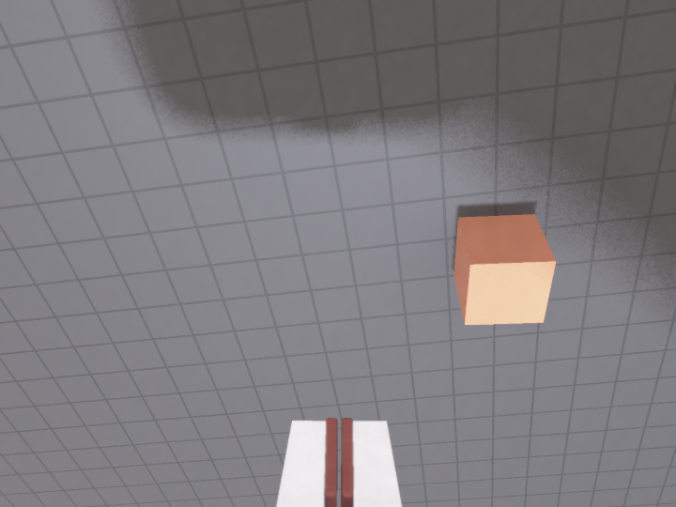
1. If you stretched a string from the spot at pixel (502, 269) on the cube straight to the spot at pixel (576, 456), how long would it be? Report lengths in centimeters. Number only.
15.3
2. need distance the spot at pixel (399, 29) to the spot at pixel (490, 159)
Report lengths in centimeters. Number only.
5.1
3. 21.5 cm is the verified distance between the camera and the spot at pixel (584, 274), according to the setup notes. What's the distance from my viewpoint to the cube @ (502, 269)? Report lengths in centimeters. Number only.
18.1
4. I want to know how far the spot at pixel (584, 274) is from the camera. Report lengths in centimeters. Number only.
21.5
